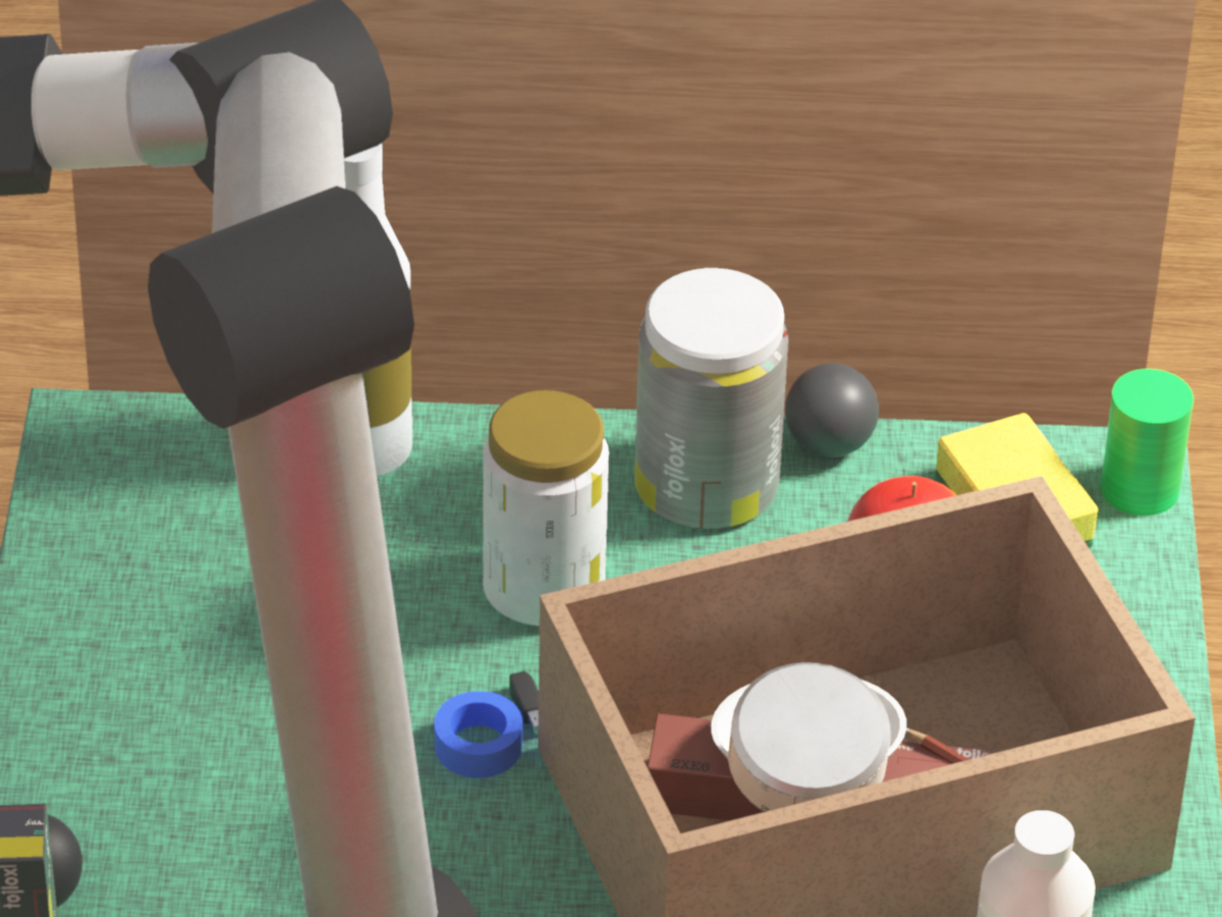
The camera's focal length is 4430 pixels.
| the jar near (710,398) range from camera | 8 feet. |
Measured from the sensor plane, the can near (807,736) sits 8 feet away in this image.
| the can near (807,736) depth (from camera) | 8 feet. |
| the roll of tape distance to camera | 8 feet. |
